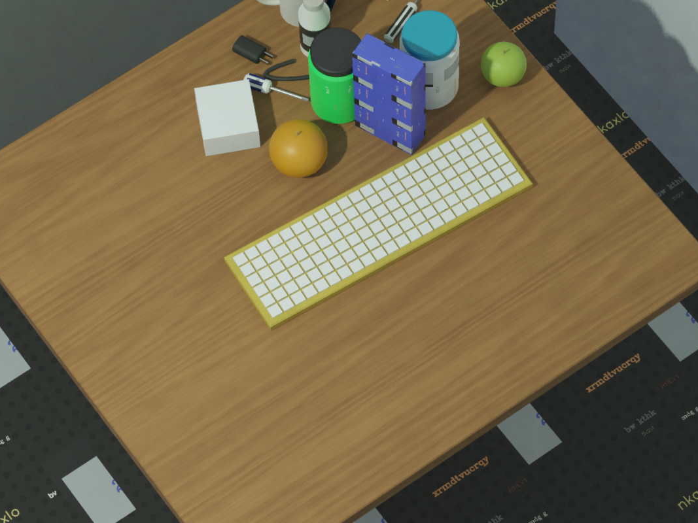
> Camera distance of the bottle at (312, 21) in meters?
4.27
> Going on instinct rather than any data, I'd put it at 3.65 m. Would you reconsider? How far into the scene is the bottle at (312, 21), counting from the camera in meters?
4.27
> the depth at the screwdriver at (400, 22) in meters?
4.36
